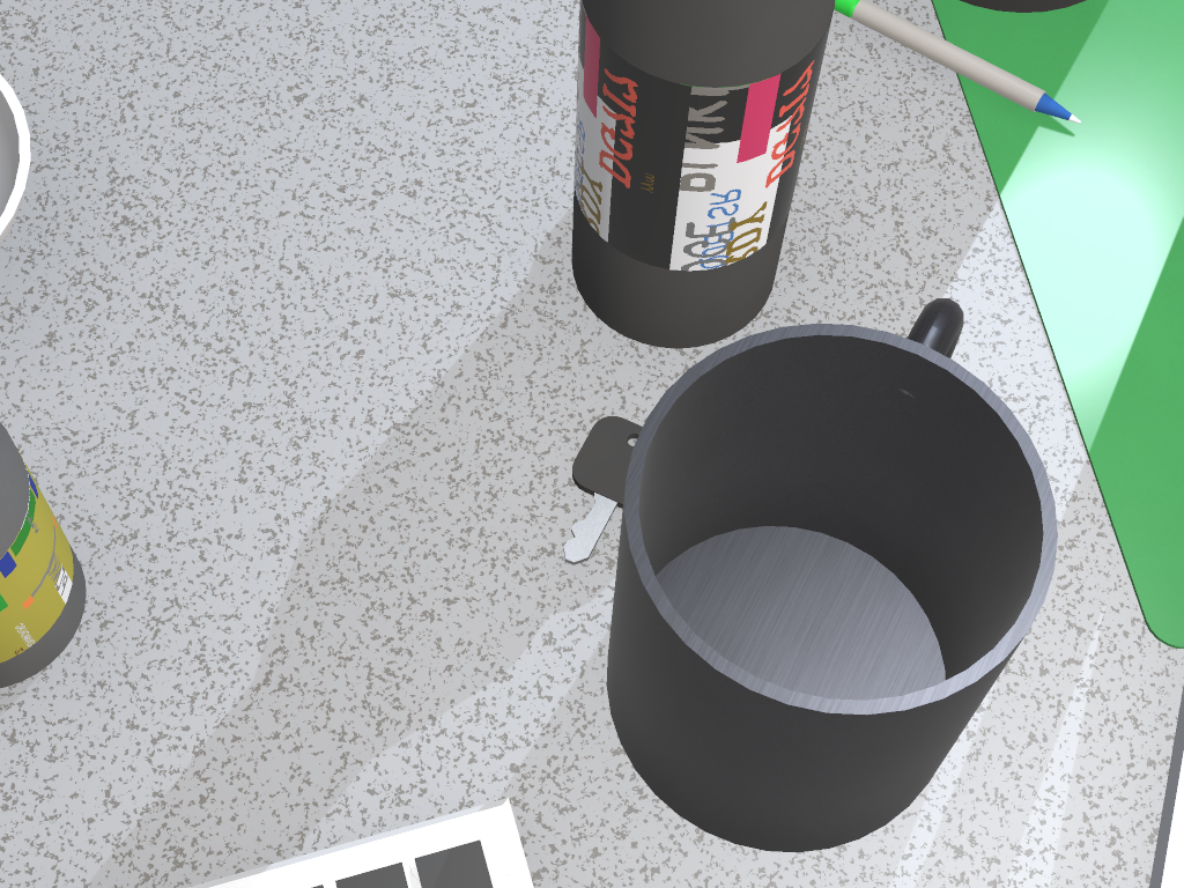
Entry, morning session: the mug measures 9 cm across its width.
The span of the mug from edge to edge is 9 cm.
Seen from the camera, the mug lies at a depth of 48 cm.
